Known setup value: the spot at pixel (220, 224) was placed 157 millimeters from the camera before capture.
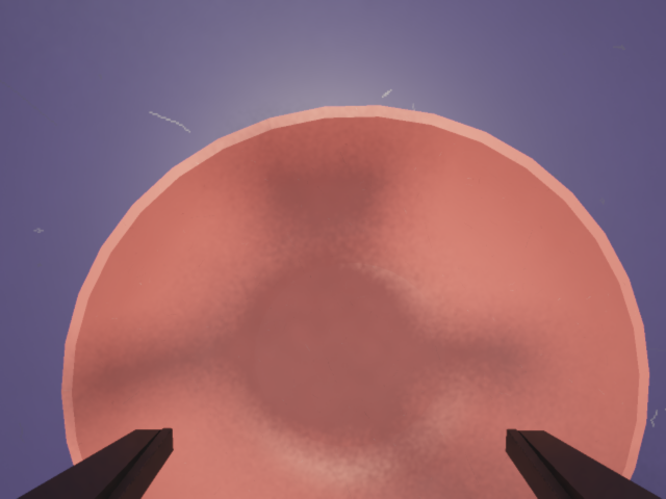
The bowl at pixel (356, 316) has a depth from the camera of 184 millimeters.
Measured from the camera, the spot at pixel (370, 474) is 190 millimeters away.
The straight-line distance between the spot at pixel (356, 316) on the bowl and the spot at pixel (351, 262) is 24 millimeters.
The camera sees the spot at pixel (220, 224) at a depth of 157 millimeters.
